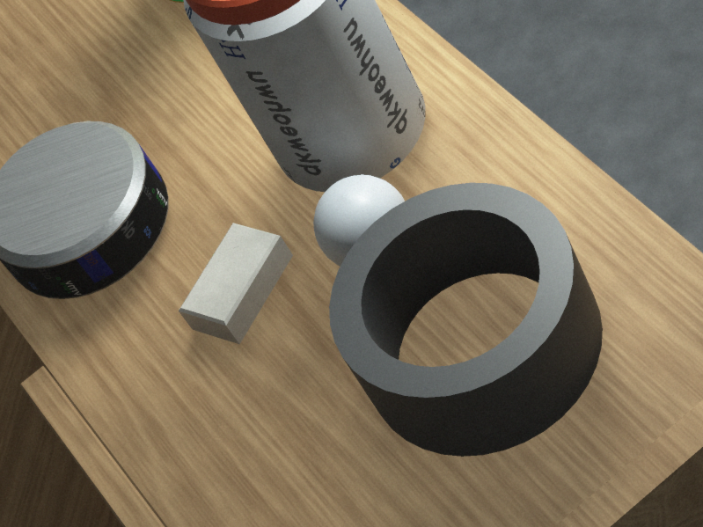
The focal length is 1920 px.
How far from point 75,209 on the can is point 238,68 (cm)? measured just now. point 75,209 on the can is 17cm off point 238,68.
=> 17cm
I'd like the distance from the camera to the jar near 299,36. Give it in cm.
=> 111.6cm
